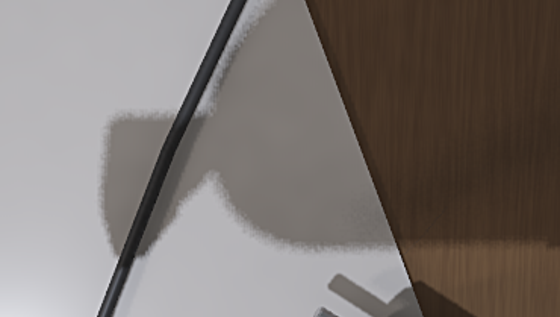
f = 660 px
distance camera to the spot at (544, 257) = 186 mm.
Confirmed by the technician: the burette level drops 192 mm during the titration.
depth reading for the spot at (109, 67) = 171 mm.
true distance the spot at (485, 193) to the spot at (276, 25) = 72 mm.
